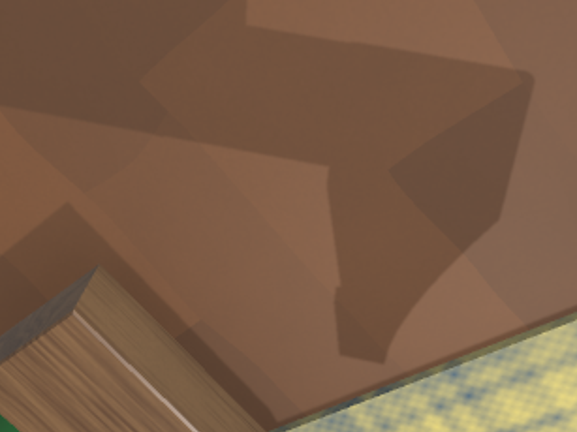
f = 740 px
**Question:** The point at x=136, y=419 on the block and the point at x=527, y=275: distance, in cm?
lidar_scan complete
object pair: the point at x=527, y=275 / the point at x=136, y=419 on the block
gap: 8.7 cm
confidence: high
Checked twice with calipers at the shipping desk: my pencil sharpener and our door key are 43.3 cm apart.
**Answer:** 8.7 cm

